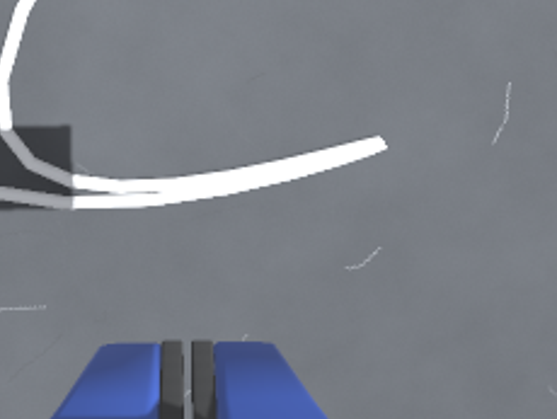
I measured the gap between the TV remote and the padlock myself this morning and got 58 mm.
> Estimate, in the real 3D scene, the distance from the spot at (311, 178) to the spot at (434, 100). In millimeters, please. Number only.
49
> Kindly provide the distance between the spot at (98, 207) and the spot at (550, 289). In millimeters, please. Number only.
167
